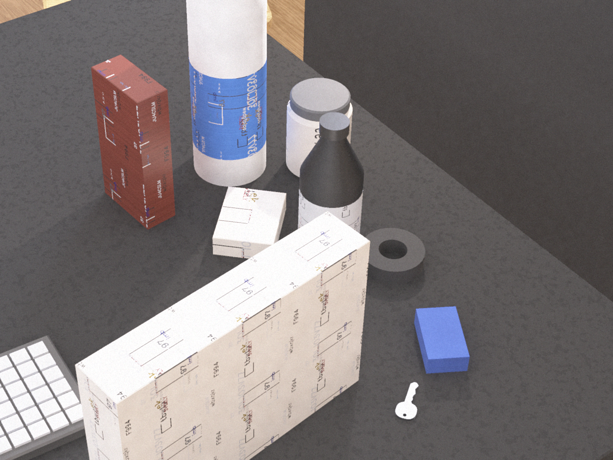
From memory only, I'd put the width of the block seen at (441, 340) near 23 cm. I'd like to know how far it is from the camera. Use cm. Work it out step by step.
True size ~ 4.6 cm
Opposite edges: (419, 345), (463, 334)
Size in pixels = sqrt((463 - 419)**2 + (345 - 334)**2) = 45 px
Focal length ~ 1190 px
Depth = focal length * true size / size in pixels = 1190 * 4.6 / 45 = 121.6 cm
